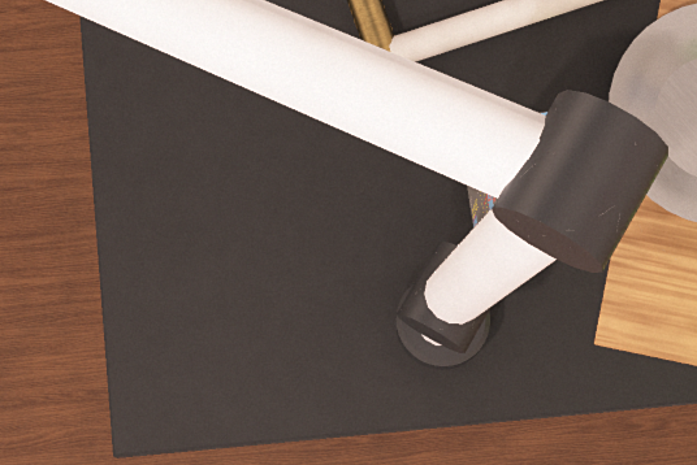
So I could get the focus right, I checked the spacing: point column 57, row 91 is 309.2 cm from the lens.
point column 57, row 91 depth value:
309.2 cm
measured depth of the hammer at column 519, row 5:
184.9 cm
